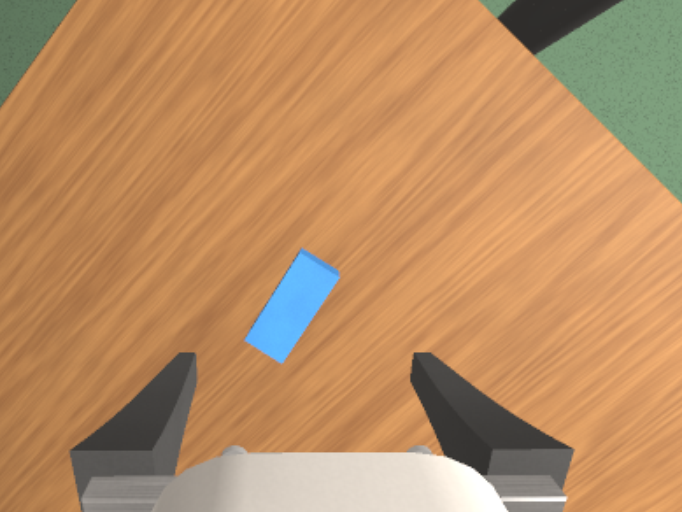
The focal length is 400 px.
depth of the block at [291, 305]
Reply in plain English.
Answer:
Approximately 195mm.
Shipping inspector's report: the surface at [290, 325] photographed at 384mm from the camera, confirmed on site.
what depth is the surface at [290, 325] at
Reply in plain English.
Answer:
384mm.
